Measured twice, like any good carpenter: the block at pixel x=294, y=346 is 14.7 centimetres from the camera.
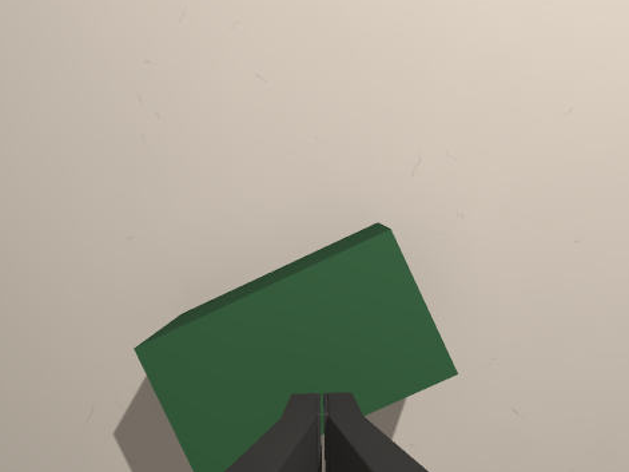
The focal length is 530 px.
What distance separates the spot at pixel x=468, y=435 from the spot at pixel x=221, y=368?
Around 10 centimetres
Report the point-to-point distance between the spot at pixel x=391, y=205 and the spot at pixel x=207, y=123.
Around 7.2 centimetres
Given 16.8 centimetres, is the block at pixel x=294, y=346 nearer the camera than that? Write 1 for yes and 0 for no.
1
